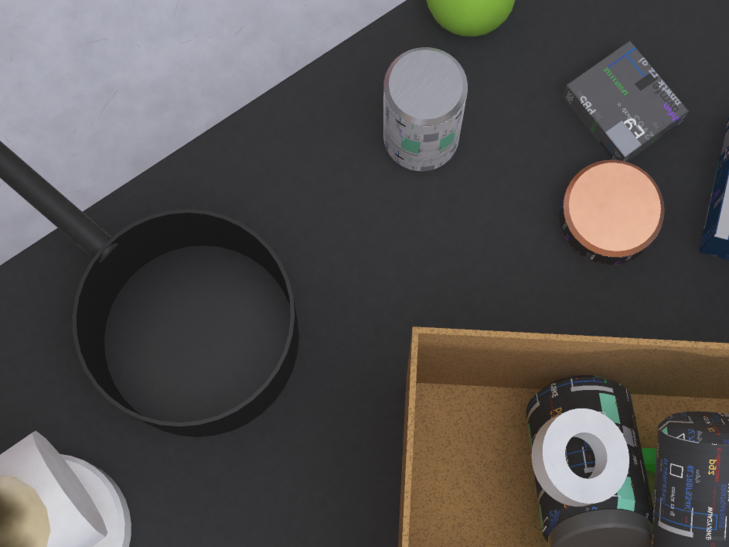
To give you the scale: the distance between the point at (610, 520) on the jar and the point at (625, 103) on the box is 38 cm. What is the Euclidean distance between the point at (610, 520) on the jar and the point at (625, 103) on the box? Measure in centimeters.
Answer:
You said it's 38 cm.
